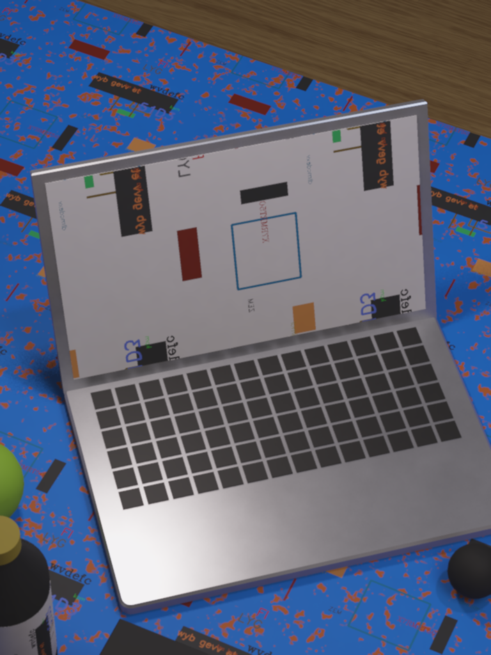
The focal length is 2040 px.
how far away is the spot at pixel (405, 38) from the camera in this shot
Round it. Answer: about 2.8 metres
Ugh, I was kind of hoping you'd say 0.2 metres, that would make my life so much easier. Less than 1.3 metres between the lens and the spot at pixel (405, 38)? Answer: no
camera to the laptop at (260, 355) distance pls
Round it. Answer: about 1.6 metres
